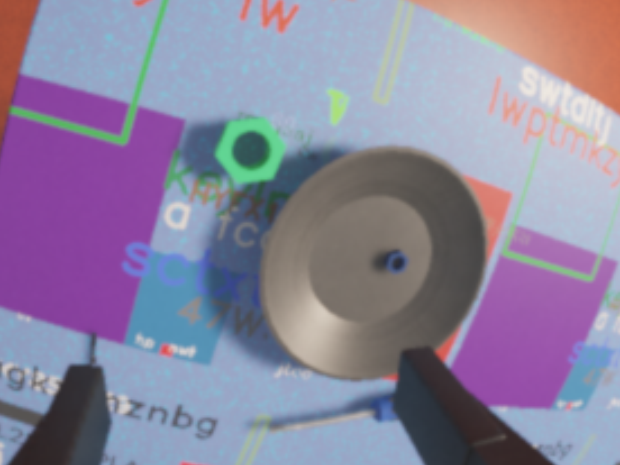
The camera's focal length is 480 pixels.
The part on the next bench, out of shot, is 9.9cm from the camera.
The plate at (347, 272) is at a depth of 29.2cm.
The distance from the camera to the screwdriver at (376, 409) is 31.7cm.
